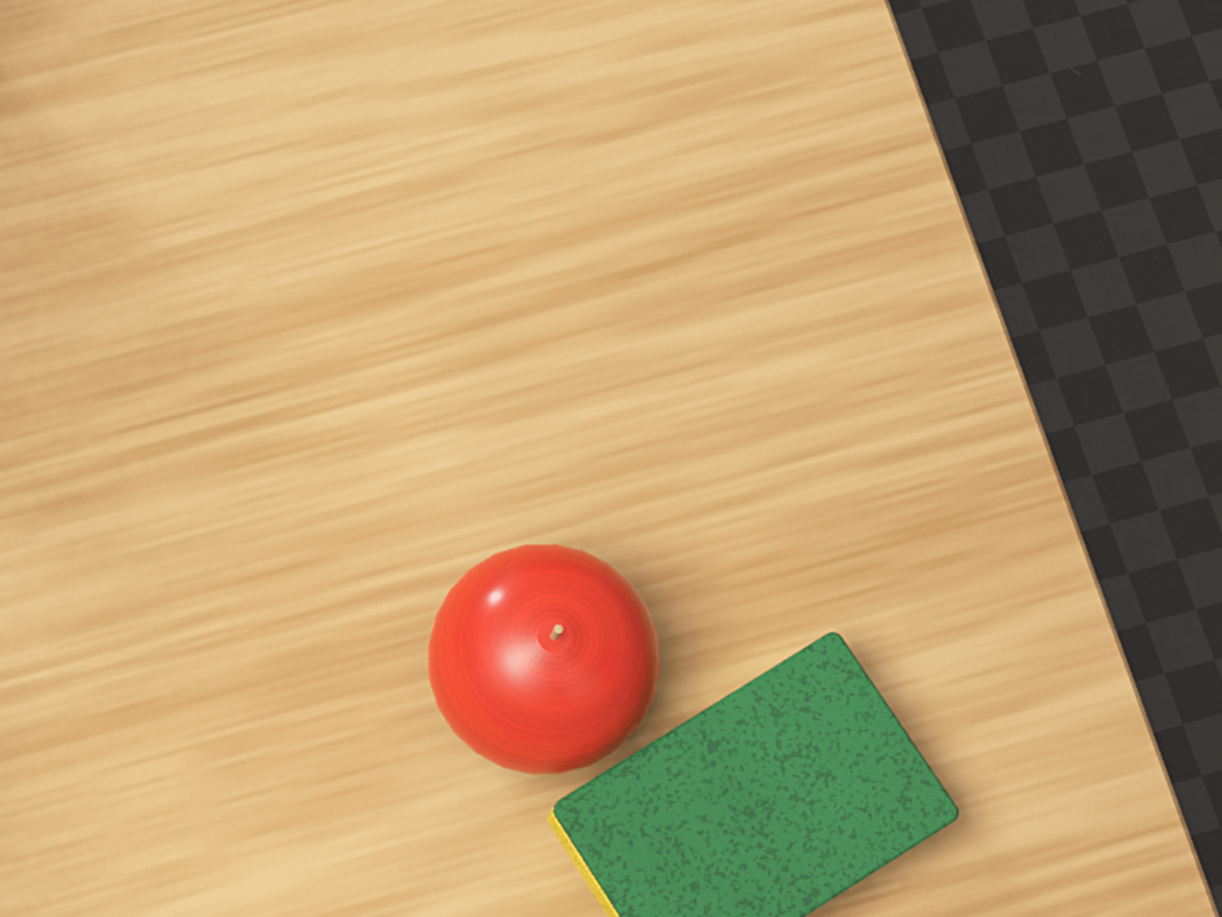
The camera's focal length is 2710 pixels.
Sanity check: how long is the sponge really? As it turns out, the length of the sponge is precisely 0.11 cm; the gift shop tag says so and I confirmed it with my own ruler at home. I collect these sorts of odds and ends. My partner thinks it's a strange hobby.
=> That 0.11 cm doesn't fit this picture. I'd estimate 0.108 meters.
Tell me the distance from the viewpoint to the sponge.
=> Roughly 0.819 meters.
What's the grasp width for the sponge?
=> That'd be about 0.068 meters.
